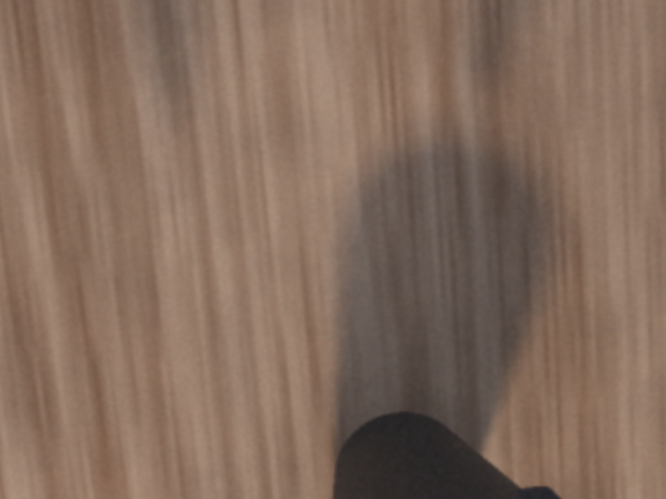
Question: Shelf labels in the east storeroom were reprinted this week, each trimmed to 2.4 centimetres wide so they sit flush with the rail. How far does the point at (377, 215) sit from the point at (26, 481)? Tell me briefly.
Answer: Around 15.5 centimetres, point to point.

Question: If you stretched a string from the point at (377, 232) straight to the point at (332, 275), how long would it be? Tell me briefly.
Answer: Around 2.1 centimetres.

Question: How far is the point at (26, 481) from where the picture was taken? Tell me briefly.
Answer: That's 23.1 centimetres.

